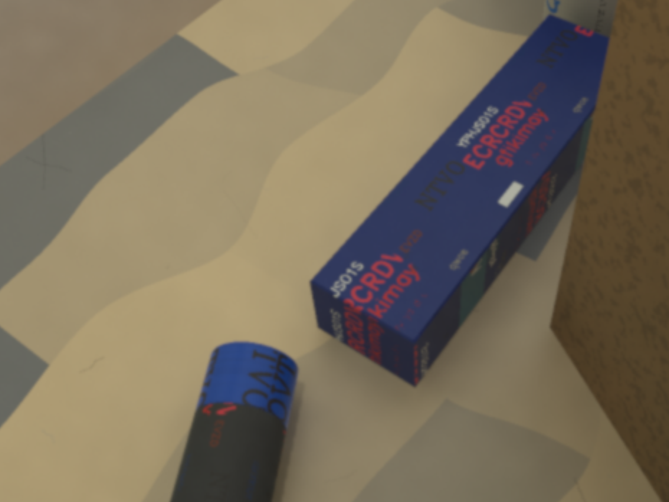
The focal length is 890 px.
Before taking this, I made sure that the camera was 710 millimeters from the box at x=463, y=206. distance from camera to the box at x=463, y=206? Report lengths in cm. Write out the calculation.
Distance = 71.0 cm (as stated)
So the depth is 71.0 cm.
